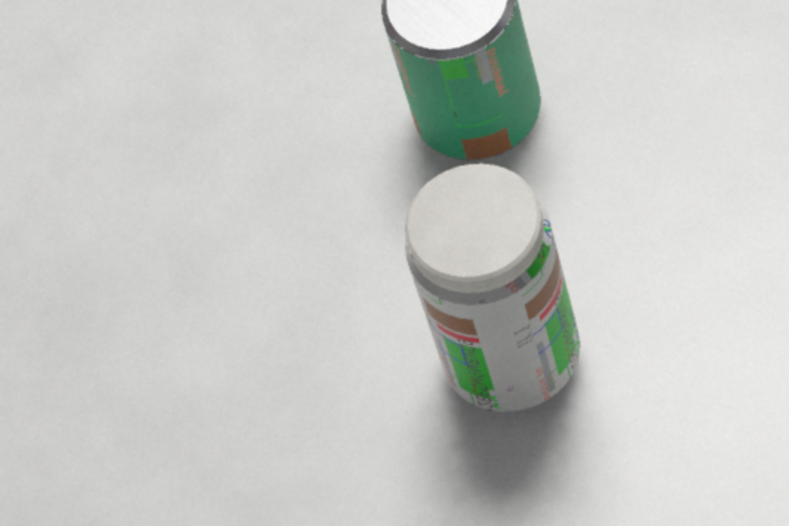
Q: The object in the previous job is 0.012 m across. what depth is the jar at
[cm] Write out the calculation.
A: Actual span ≈ 7.4 cm
Opposite edges: (424, 310), (561, 264)
Span in pixels = √((561 − 424)² + (310 − 264)²) = 145 px
Focal length ≈ 3380 px
Depth = focal length × actual span ÷ span in pixels = 3380 × 7.4 ÷ 145 = 172.5 cm
